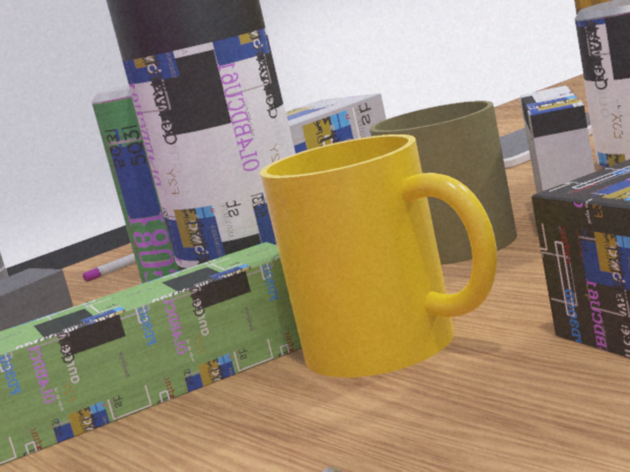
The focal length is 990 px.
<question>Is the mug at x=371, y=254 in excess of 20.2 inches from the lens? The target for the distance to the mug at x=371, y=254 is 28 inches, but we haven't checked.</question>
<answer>no</answer>
